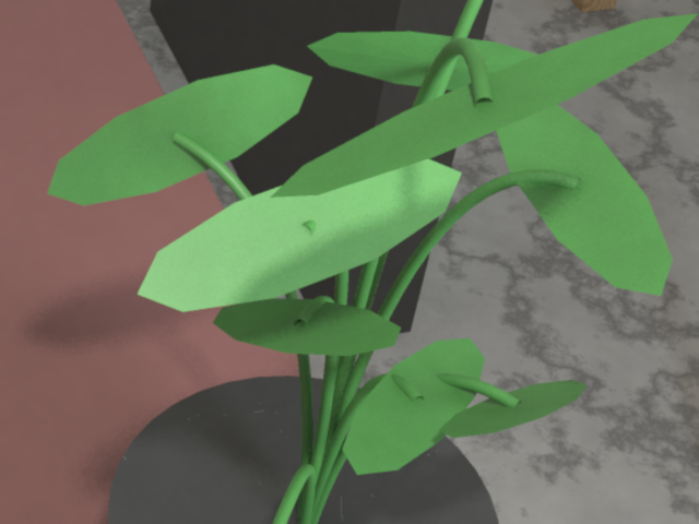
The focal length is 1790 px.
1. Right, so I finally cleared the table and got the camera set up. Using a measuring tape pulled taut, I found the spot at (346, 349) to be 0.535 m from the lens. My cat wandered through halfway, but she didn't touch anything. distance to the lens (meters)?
0.535 m.
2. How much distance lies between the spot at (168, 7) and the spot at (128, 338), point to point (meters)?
1.422 m.
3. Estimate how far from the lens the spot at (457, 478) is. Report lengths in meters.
0.757 m.
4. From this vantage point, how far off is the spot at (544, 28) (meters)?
2.566 m.
